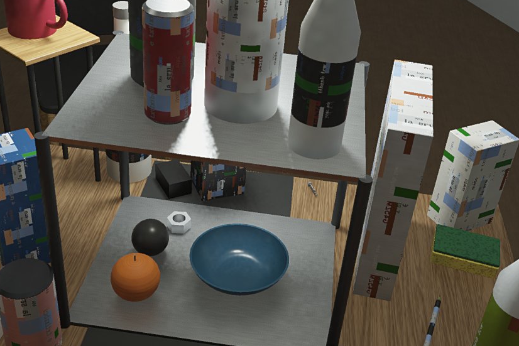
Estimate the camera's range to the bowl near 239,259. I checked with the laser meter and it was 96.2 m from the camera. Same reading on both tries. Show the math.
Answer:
96.2 m can't be right, so I'll go by the picture.
True size: about 14.1 cm
Opposite edges: (190, 259), (288, 259)
Size in the image = 288 - 190 = 98 px
Focal length: about 670 px
Depth = focal length * true size / size in the image = 670 * 14.1 / 98 = 96.4 cm
